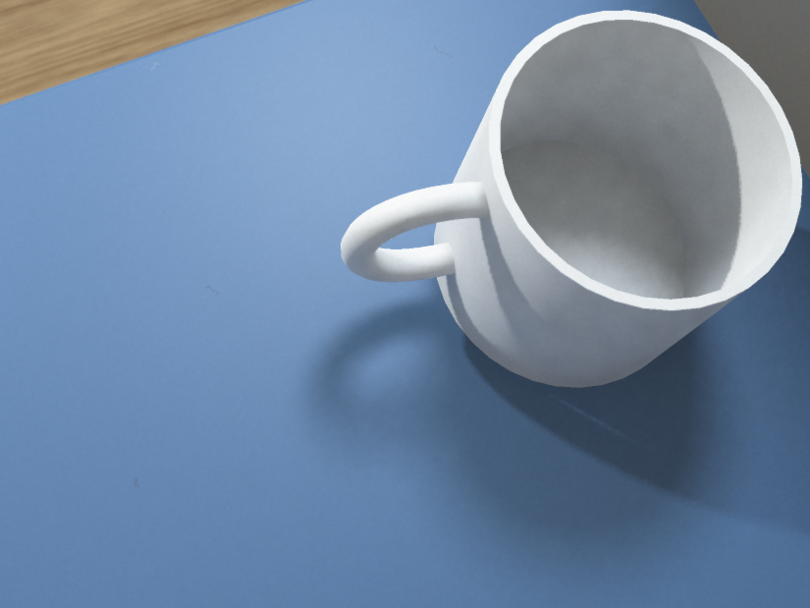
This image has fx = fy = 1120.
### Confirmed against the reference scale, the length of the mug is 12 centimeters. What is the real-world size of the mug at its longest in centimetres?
12 cm

